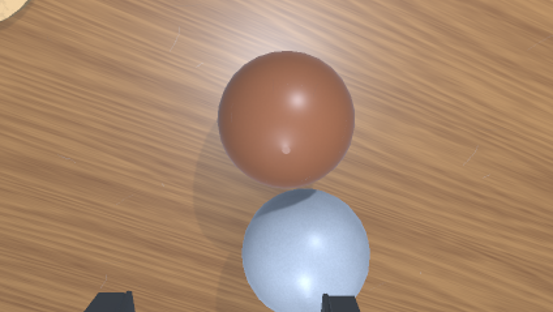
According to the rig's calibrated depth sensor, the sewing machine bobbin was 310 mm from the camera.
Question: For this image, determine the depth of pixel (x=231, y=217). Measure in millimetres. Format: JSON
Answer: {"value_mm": 234}

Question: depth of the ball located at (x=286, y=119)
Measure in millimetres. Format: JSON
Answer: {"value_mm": 148}

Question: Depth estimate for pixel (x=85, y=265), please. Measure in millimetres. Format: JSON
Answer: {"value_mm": 252}

